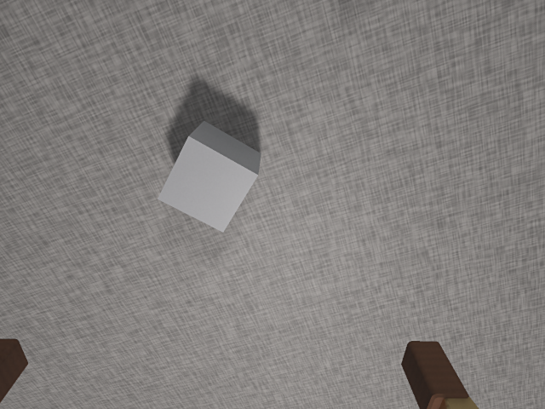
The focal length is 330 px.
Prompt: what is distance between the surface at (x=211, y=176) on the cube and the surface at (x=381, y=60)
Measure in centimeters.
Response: 11.1 cm

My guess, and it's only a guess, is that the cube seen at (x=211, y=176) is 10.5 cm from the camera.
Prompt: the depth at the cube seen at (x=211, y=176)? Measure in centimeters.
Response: Depth: 16.8 cm.

